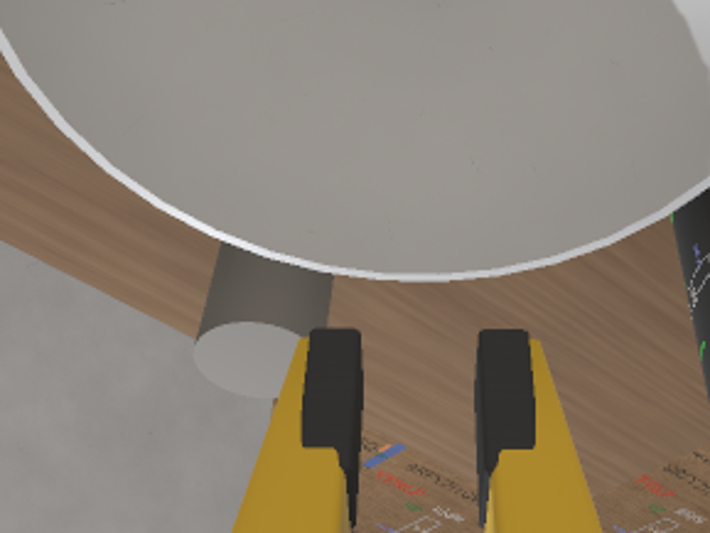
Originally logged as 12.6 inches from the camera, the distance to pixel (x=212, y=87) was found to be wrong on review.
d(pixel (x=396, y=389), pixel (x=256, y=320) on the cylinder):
4.5 inches
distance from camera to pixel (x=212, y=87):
10.5 inches
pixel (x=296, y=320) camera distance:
12.4 inches
